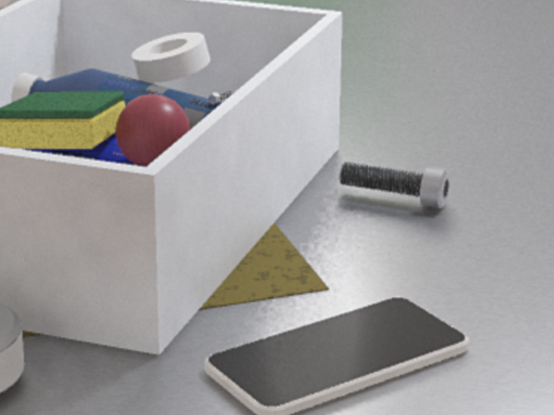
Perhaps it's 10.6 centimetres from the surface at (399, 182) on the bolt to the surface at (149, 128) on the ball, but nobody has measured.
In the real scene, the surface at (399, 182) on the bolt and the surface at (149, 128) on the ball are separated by 22.9 centimetres, point to point.
